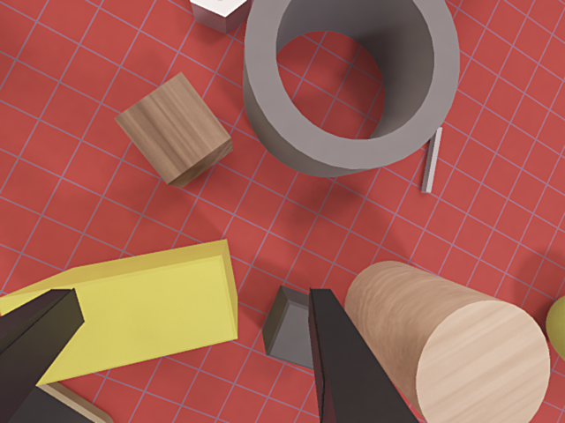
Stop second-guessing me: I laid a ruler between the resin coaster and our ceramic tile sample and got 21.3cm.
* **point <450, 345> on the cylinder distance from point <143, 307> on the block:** 12.2cm
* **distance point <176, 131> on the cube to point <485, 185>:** 19.8cm
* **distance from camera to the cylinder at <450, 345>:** 11.4cm
